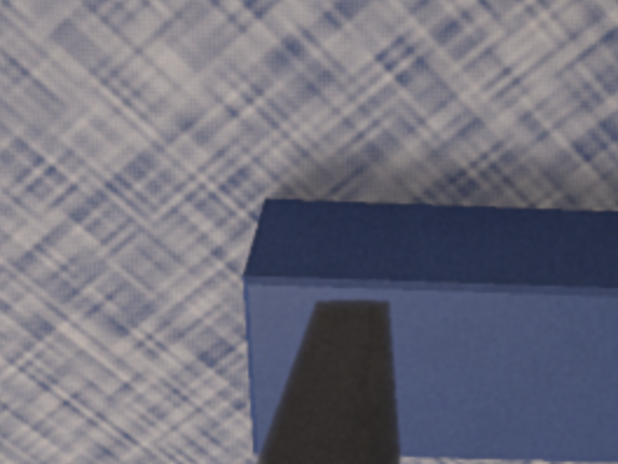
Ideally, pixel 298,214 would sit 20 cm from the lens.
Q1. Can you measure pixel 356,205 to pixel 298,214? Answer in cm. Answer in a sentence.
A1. From pixel 356,205 to pixel 298,214 it is 1.3 cm.

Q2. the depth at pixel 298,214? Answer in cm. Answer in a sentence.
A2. The range from the camera to pixel 298,214 is 26 cm.

